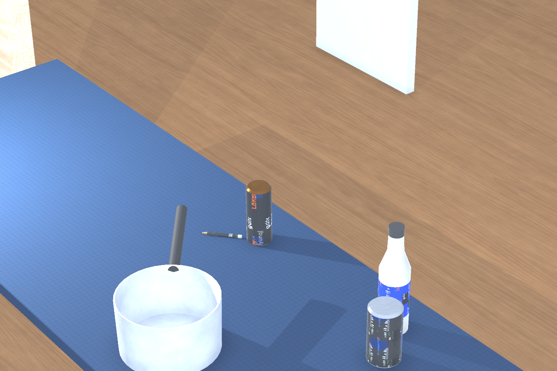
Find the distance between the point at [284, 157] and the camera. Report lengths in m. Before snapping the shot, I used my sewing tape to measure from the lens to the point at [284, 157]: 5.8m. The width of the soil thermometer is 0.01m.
5.8
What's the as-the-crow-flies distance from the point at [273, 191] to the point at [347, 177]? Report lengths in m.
0.3
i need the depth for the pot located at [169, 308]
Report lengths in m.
3.3
